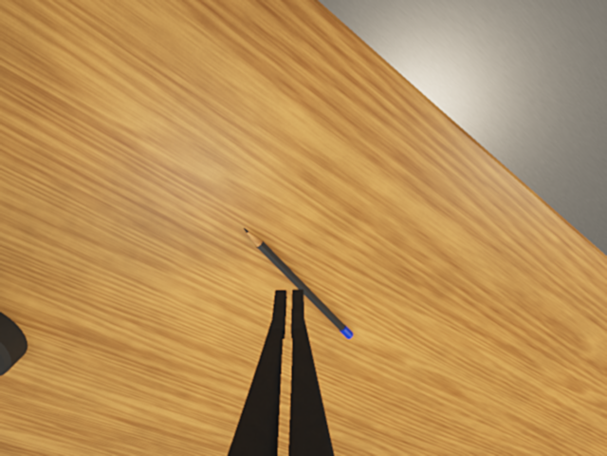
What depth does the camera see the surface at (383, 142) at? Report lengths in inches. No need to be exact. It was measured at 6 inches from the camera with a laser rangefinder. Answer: That's 6 inches.
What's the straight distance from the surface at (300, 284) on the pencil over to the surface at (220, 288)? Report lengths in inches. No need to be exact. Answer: It comes to 2 inches.
